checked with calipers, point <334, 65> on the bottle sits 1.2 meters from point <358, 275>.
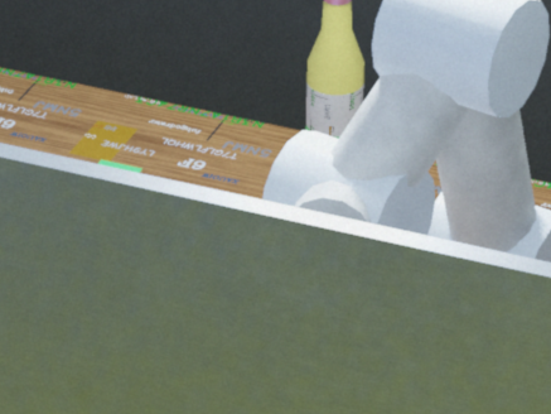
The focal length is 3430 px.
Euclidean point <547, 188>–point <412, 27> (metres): 1
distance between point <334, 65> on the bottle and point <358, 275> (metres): 1.2
